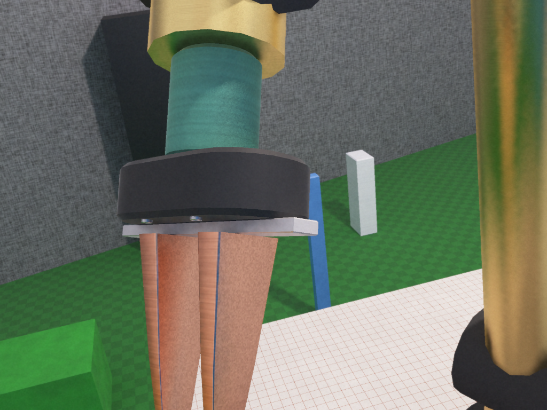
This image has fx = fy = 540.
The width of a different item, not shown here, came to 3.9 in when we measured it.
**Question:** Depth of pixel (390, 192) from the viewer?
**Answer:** 118 in

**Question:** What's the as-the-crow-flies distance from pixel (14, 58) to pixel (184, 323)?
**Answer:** 94 in

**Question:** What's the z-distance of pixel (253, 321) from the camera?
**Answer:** 9 in

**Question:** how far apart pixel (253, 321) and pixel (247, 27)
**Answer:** 5 in

